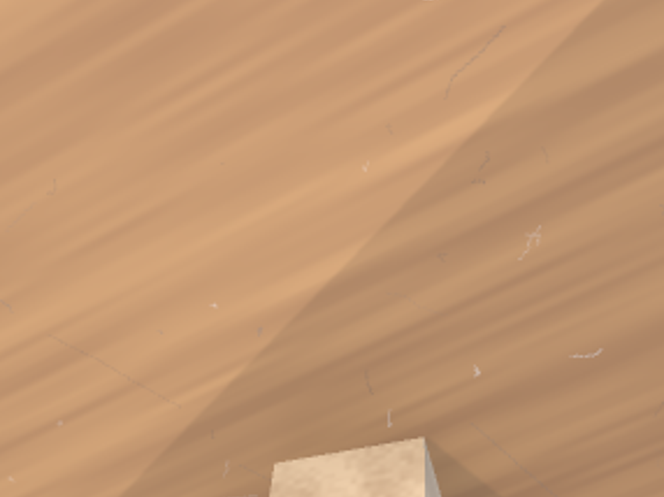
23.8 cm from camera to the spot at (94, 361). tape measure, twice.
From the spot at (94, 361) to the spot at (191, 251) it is 3.8 cm.
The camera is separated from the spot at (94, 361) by 23.8 cm.
